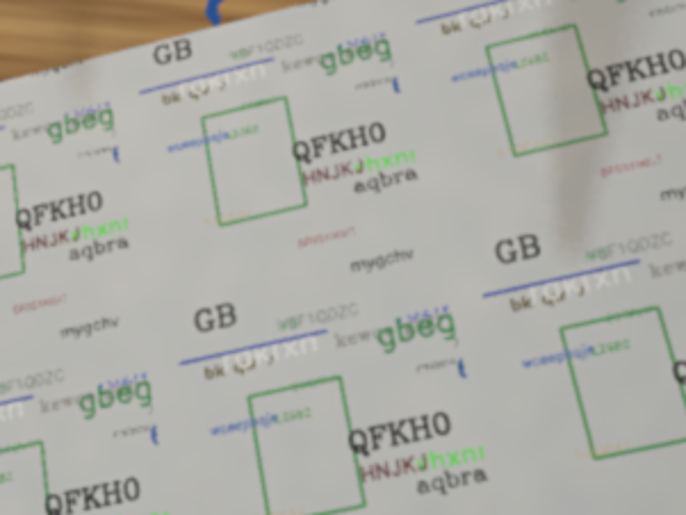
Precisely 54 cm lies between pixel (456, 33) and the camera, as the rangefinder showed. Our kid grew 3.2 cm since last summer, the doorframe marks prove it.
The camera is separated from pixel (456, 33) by 54 cm.
